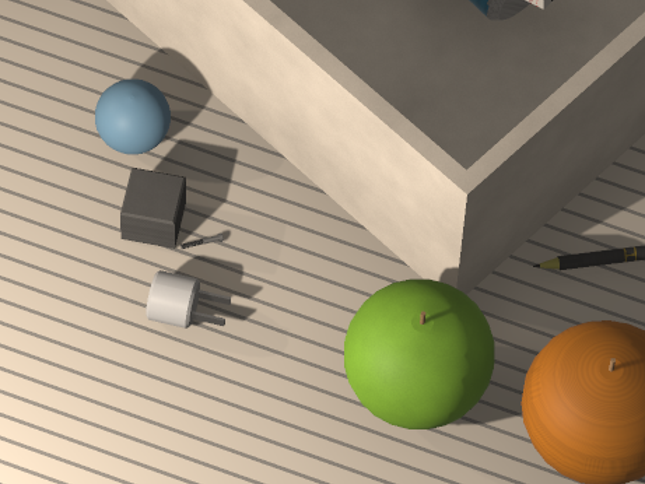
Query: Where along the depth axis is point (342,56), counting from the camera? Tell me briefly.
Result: 2.17 m.
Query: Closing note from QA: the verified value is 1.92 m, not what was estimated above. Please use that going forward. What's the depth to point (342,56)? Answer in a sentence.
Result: That's 1.92 m.
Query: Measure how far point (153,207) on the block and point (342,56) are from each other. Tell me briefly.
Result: Straight line: 0.13 m.
